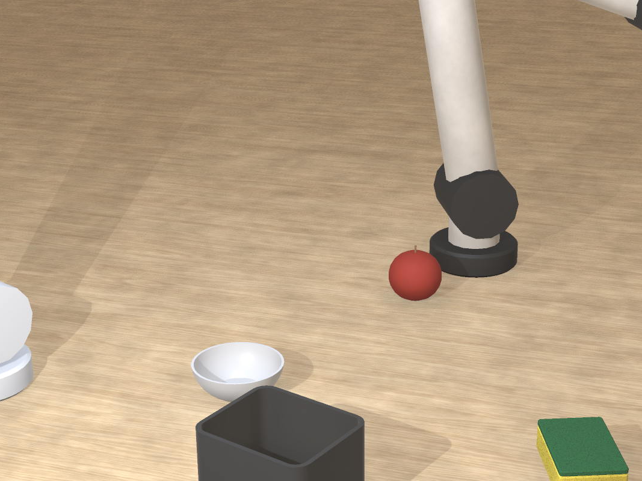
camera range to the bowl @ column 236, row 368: 1.58 m
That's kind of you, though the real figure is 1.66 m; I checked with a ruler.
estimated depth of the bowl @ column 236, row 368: 1.66 m
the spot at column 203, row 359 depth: 1.64 m
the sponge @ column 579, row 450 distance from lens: 1.42 m
